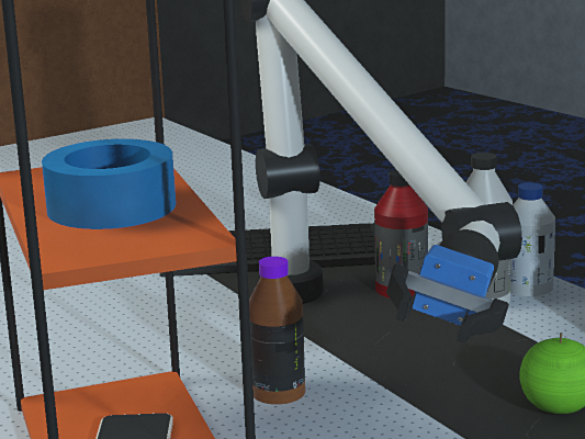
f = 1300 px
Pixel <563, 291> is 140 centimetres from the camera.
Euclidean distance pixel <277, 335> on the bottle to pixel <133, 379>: 15 centimetres
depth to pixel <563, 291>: 140 centimetres
